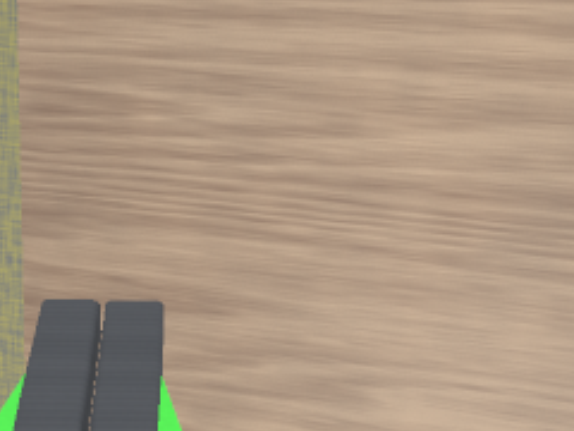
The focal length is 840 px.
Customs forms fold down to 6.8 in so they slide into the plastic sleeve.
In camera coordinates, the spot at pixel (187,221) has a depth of 15.8 in.
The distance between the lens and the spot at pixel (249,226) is 15.7 in.
